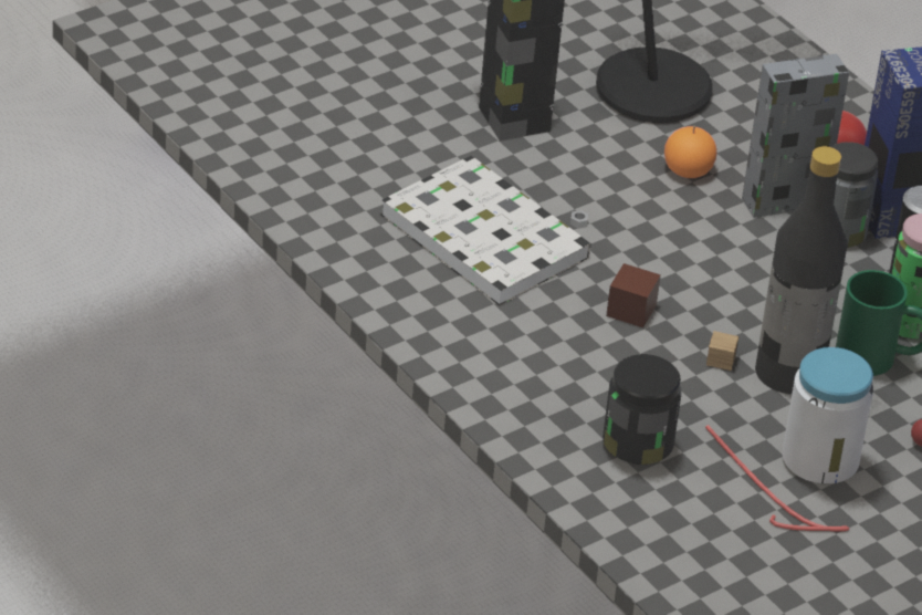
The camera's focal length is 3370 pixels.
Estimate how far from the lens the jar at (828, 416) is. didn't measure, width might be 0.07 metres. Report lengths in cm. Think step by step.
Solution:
Actual size ≈ 8.0 cm
Edges: (789, 408), (865, 422)
Apparent size = √((865 - 789)² + (422 - 408)²) = 77 px
Depth = focal length × actual size / apparent size = 3370 × 8.0 / 77 = 350.1 cm
